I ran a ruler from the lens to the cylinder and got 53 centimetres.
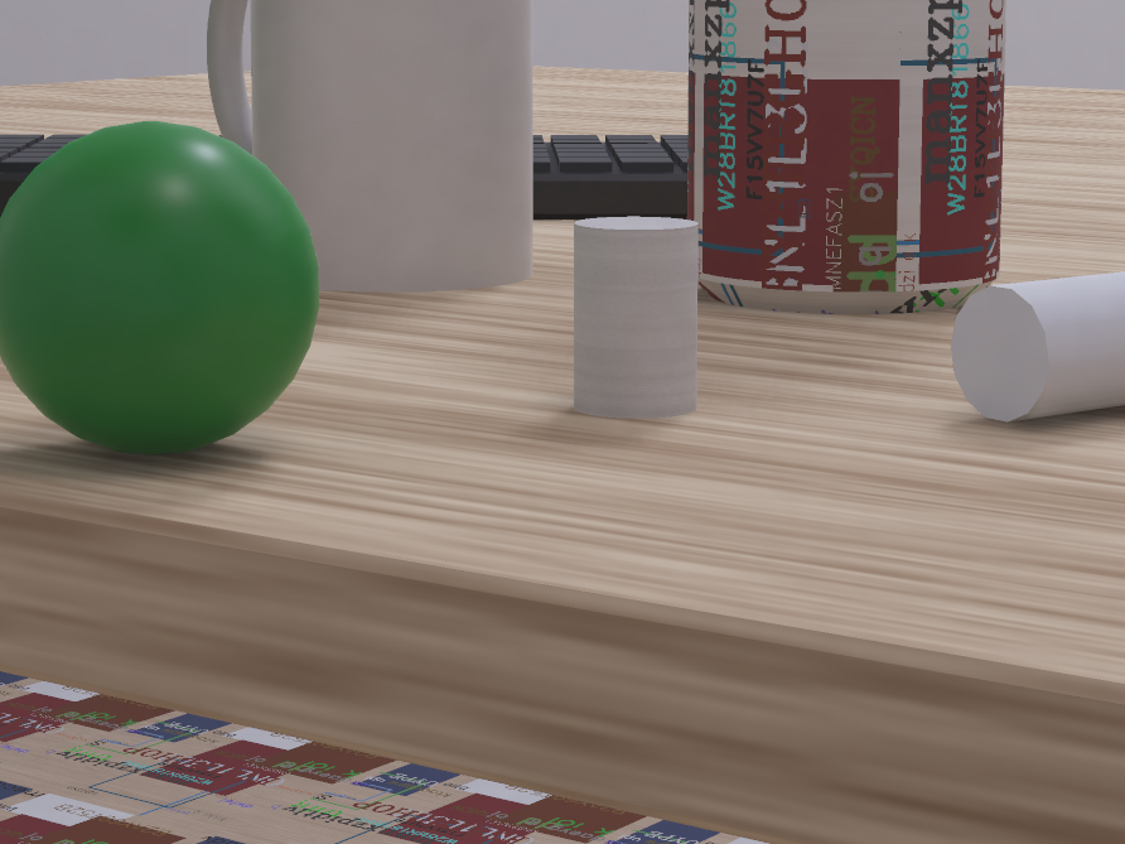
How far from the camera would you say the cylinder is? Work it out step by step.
Depth = 53.0 cm, as given
No estimate is needed, so the answer is 53.0 cm.
